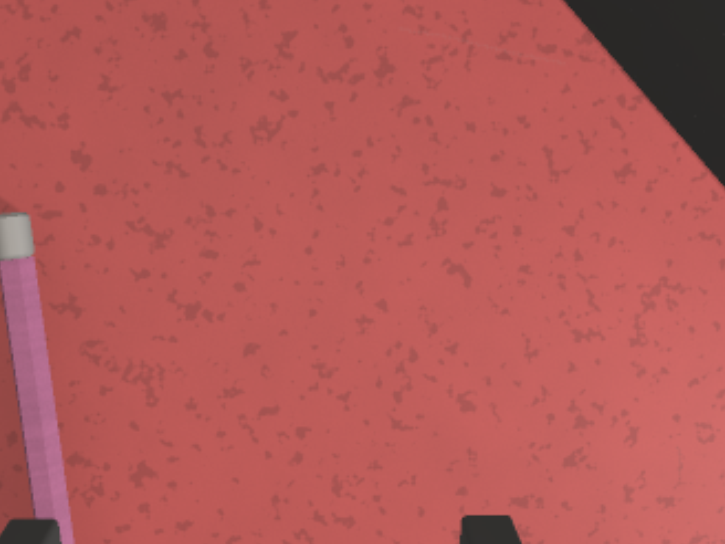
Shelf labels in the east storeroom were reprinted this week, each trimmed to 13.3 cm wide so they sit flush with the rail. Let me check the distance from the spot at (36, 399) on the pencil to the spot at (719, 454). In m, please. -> Close to 0.19 meters.
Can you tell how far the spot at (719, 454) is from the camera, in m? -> 0.191 meters or so.
